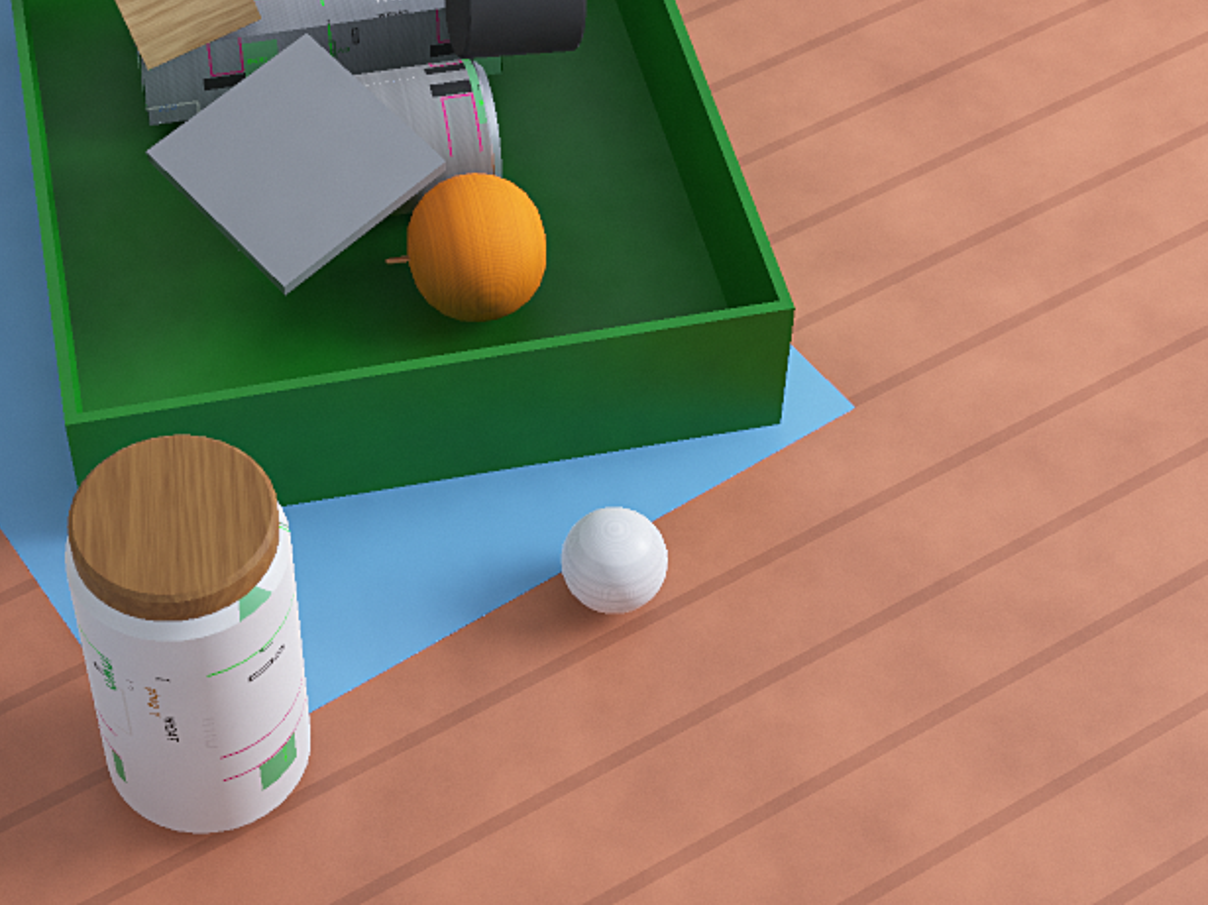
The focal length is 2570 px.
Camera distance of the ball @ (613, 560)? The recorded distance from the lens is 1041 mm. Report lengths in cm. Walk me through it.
Distance: about 104.1 cm (as stated)
There's nothing to calculate: the depth is 104.1 cm.
